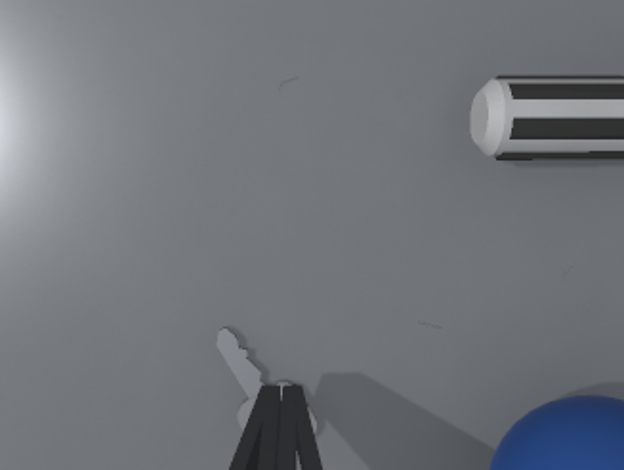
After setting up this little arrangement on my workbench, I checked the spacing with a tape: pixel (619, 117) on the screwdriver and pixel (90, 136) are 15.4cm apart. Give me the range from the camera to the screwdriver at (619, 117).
~15.8cm
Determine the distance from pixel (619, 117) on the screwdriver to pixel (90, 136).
15.4cm
